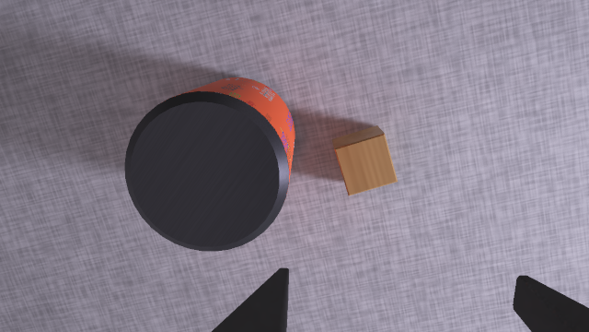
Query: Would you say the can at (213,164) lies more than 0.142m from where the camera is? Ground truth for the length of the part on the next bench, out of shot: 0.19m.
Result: yes
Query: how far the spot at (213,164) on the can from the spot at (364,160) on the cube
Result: 0.111m
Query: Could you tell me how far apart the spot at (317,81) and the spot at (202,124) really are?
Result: 0.122m
